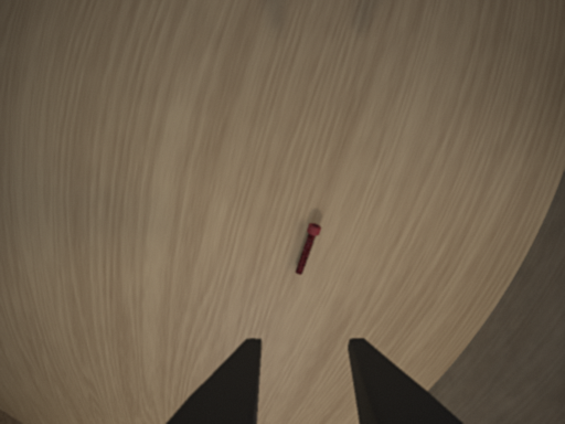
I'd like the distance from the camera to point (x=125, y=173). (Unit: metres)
0.155 m

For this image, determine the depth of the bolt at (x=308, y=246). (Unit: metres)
0.17 m

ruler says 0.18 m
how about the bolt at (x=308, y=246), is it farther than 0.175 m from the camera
yes

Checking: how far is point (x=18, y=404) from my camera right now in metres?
0.307 m

